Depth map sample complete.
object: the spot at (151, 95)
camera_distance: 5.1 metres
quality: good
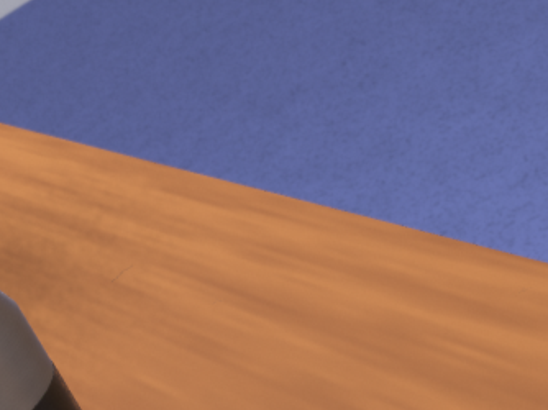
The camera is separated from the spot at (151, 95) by 5.1 metres.
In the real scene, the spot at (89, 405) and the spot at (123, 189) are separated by 0.2 metres, point to point.
